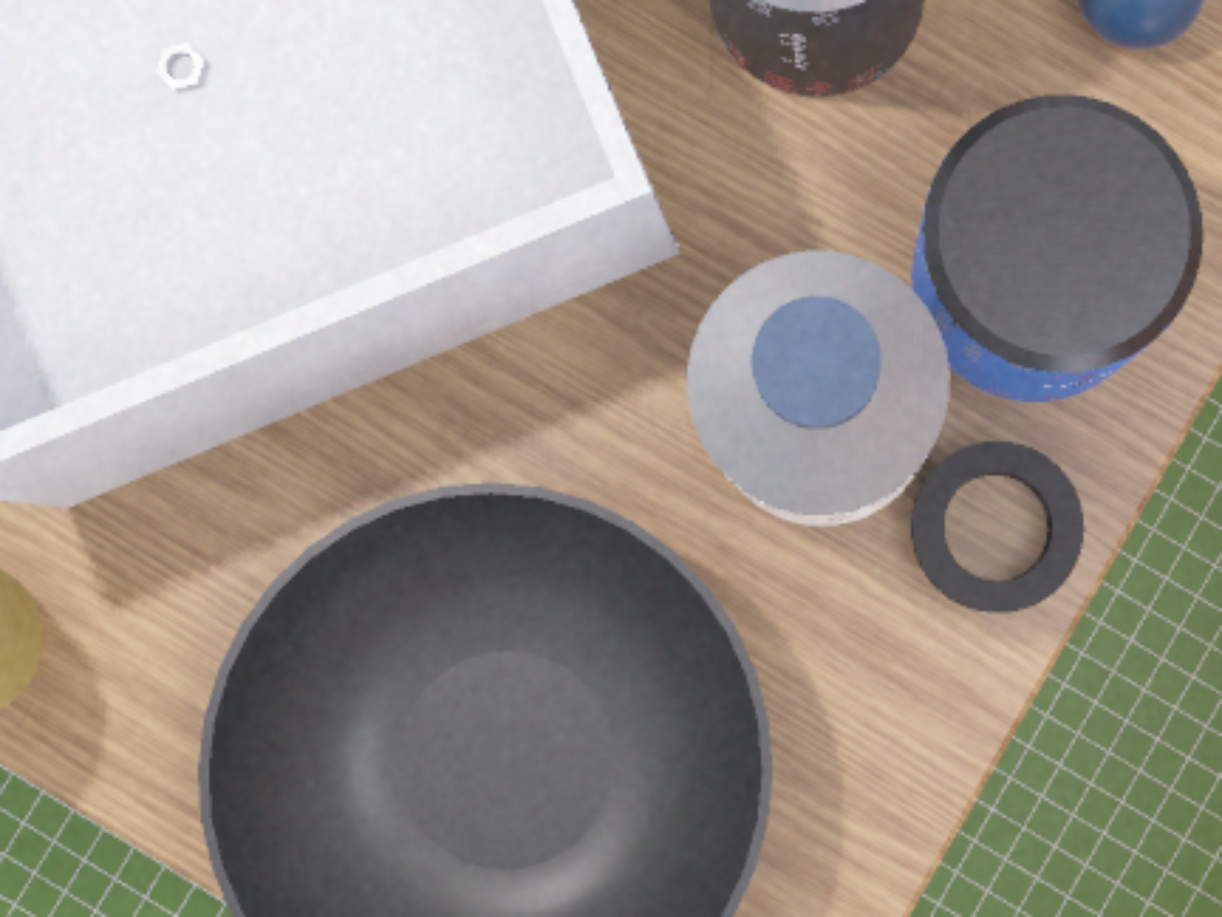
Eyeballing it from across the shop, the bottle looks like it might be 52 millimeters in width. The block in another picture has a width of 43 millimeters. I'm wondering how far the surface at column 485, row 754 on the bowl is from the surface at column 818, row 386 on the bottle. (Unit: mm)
Roughly 228 millimeters.
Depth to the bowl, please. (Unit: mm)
That's 749 millimeters.
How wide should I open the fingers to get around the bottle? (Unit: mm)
Close to 66 millimeters.
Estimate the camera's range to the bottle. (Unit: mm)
It's roughly 579 millimeters from the lens.
